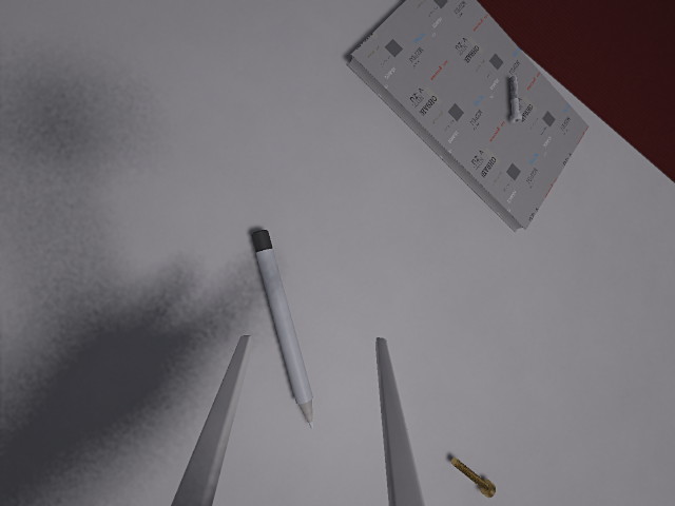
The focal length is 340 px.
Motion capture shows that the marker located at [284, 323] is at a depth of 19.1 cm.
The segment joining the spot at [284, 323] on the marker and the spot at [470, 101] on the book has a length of 20.9 cm.
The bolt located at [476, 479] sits 21.8 cm from the camera.
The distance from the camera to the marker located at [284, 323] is 19.1 cm.
